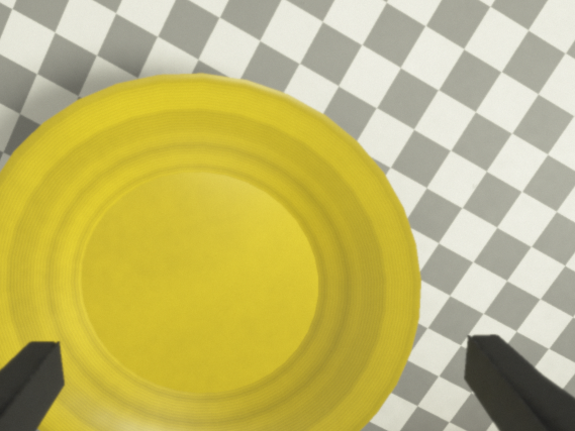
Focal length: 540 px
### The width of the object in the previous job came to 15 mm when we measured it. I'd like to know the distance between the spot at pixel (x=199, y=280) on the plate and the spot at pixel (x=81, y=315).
Going straight from the spot at pixel (x=199, y=280) on the plate to the spot at pixel (x=81, y=315) covers 53 mm.

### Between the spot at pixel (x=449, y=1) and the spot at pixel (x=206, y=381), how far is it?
The 3D distance between the spot at pixel (x=206, y=381) and the spot at pixel (x=449, y=1) comes to 184 mm.

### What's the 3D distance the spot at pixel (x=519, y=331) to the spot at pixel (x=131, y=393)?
Going straight from the spot at pixel (x=519, y=331) to the spot at pixel (x=131, y=393) covers 172 mm.

